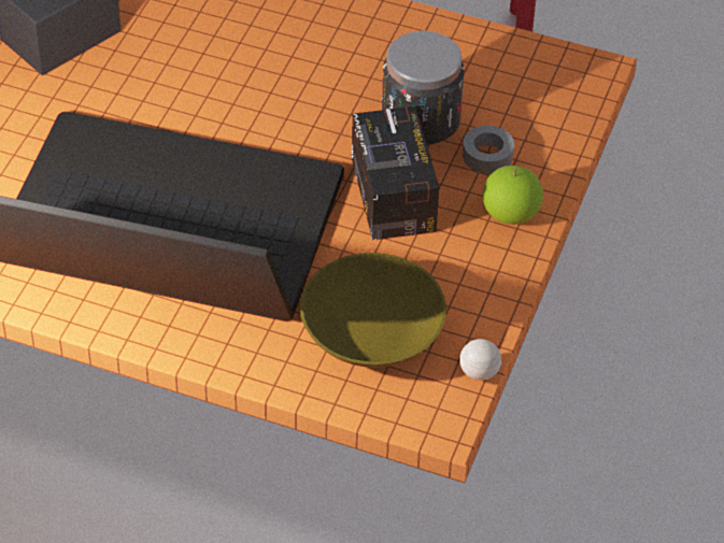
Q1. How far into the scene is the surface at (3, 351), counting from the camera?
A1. That's 3.3 m.

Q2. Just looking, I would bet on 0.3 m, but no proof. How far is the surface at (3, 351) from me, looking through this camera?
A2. It's about 3.3 m away.

